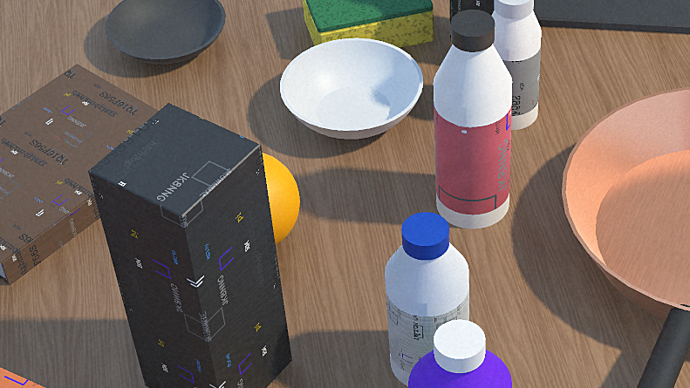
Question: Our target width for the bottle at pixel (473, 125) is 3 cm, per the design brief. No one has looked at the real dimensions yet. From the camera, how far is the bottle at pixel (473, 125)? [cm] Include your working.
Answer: Real size ≈ 5.4 cm
Edge pixels: (434, 119), (510, 119)
Size in pixels = 510 - 434 = 76 px
Focal length ≈ 1470 px
Depth = focal length · real size / size in pixels = 1470 · 5.4 / 76 = 104.4 cm
